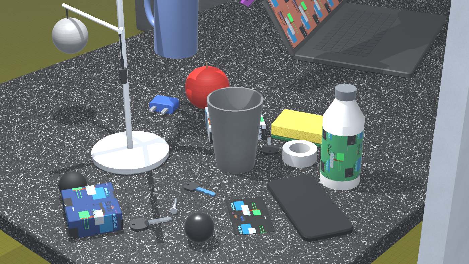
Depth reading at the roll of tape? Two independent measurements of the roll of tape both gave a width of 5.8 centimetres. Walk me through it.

Real span = 5.8 cm (from the question)
Endpoints: (282, 153), (316, 153)
Span in the image = 316 − 282 = 34 px
Focal length ≈ 790 px
Distance from the camera = focal length × real span ÷ span in the image = 790 × 5.8 ÷ 34 = 134.8 cm
